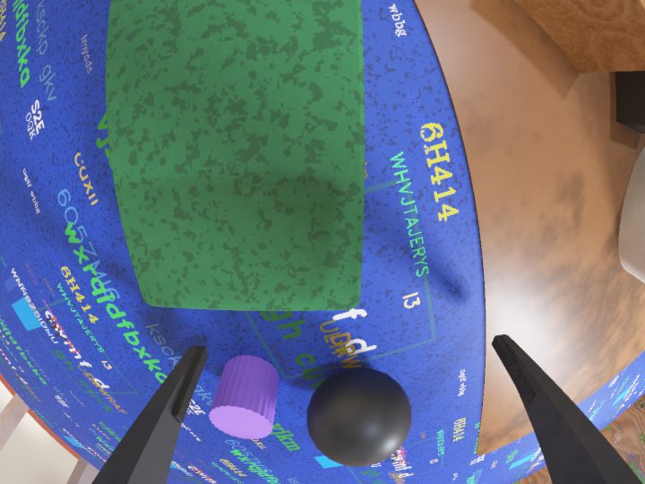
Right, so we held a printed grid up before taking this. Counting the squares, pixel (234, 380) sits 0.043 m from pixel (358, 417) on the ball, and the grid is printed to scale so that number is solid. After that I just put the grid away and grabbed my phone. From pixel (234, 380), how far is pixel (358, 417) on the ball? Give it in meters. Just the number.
0.043
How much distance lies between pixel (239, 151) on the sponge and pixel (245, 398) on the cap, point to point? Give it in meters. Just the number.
0.074
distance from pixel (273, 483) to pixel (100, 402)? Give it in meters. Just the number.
0.13
